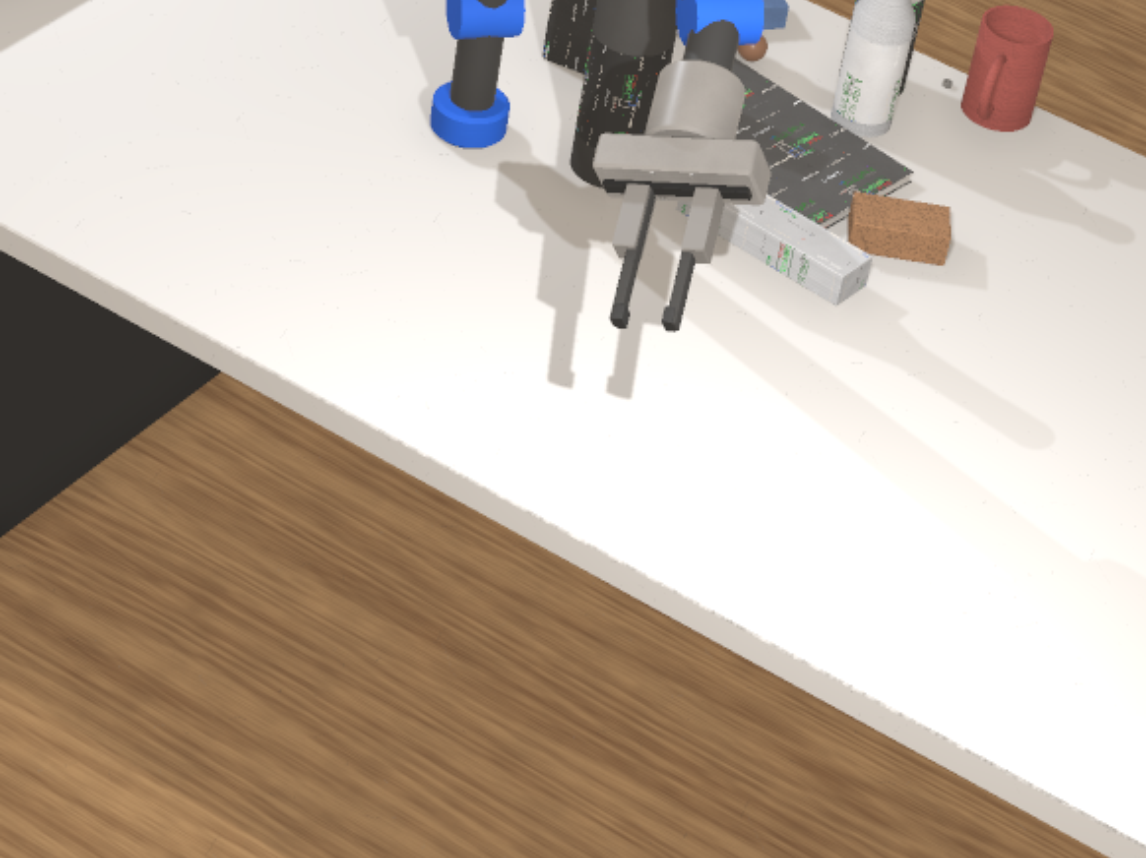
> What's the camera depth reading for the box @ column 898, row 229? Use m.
Roughly 2.98 metres.
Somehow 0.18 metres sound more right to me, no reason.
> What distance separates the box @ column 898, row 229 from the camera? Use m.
2.98 metres from the camera.
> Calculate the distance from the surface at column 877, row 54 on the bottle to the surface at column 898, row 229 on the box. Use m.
Roughly 0.2 metres.
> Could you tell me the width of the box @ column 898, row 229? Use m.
Around 0.06 metres across.
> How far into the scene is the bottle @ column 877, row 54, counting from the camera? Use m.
I'd estimate 3.1 metres.
